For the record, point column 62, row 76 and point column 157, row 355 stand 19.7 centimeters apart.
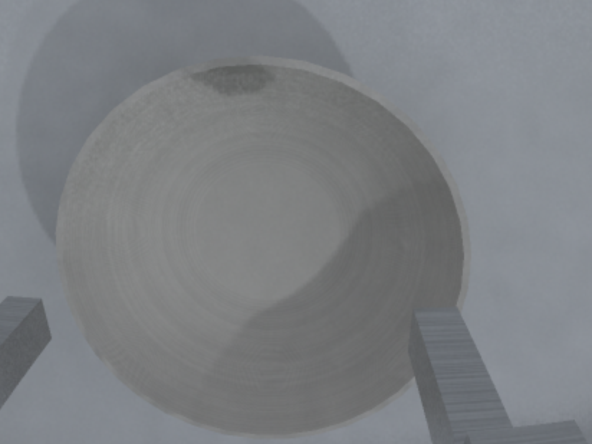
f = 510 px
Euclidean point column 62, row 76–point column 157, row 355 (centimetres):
19.7
